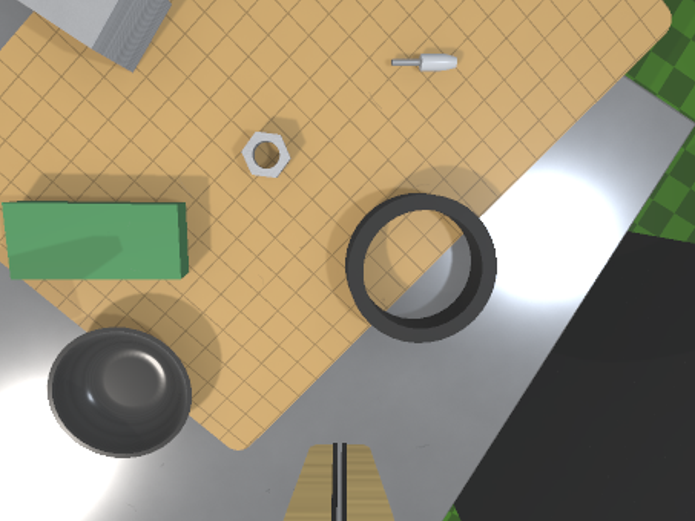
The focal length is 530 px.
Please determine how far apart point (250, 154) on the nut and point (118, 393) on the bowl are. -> Taking depth into account, point (250, 154) on the nut and point (118, 393) on the bowl are 18.2 centimetres apart.
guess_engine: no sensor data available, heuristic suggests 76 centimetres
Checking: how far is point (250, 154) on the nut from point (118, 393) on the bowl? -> The vector from point (250, 154) on the nut to point (118, 393) on the bowl has a length of 18.2 centimetres.
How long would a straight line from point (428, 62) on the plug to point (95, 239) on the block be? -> As the crow flies, point (428, 62) on the plug to point (95, 239) on the block is 22.6 centimetres.
